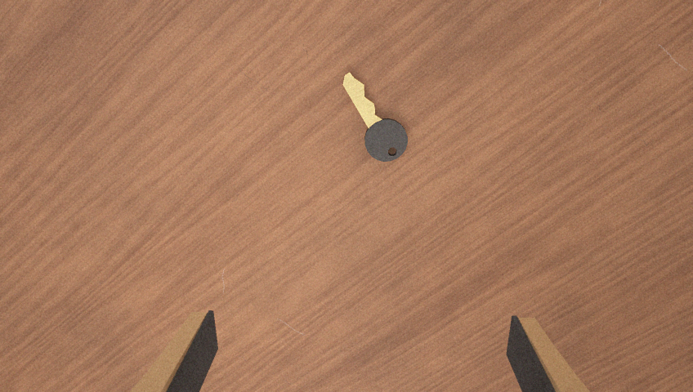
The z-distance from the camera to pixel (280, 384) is 0.26 m.
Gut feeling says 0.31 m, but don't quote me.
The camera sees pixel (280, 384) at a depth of 0.26 m.
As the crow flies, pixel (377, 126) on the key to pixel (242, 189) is 0.07 m.
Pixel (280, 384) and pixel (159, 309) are 0.08 m apart.
